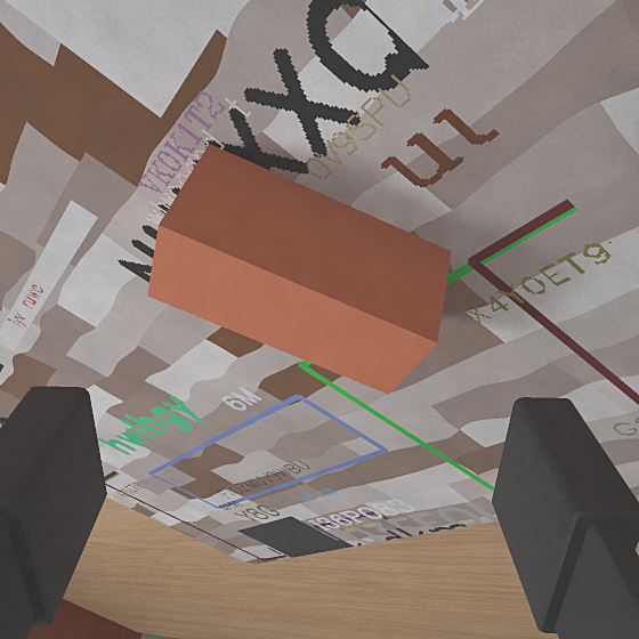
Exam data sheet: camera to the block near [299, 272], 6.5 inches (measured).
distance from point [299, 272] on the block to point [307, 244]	0.4 inches
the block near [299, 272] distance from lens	6.5 inches
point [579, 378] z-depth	8.8 inches
